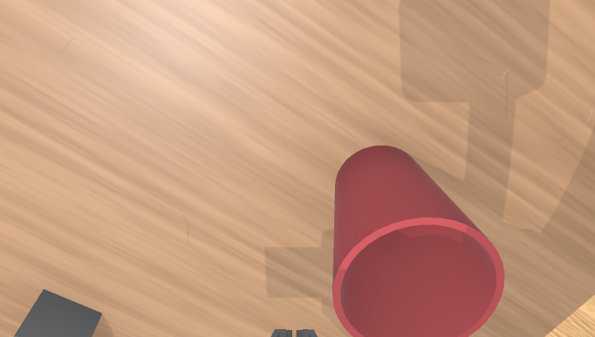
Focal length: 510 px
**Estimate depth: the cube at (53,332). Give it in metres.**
0.275 m.

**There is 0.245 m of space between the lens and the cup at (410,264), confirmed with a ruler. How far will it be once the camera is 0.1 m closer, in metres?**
0.145 m.

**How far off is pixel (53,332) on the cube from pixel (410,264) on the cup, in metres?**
0.193 m.

